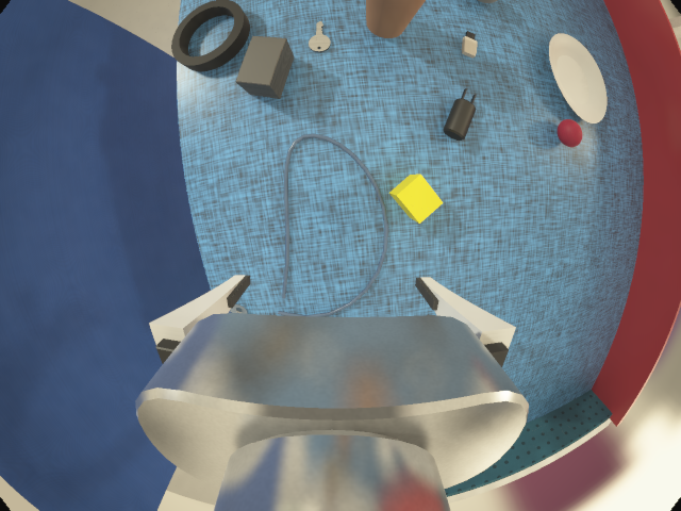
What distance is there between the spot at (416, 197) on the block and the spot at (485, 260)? 0.145 m.
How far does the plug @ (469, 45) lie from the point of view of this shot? 0.214 m.
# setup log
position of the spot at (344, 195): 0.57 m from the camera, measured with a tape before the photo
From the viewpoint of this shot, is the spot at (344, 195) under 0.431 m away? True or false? False.
